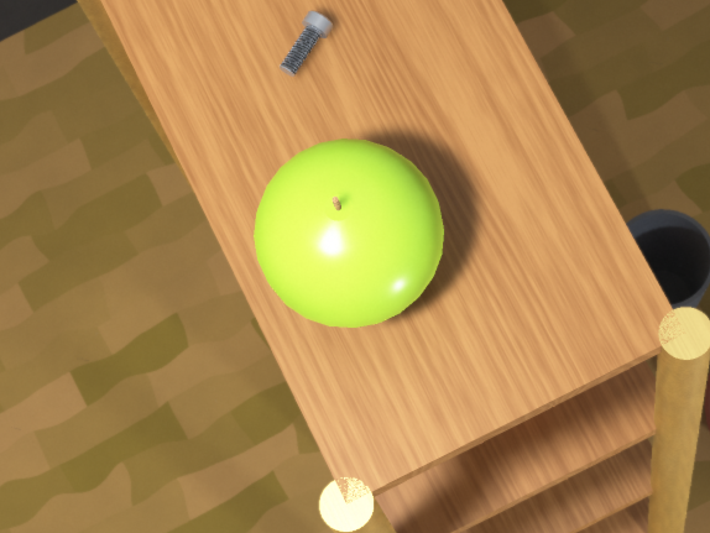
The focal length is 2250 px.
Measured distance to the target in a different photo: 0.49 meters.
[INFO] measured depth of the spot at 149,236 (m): 1.64
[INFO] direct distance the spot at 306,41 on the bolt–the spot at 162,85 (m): 0.06
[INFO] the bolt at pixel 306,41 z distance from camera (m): 0.94
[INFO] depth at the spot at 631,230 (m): 1.5
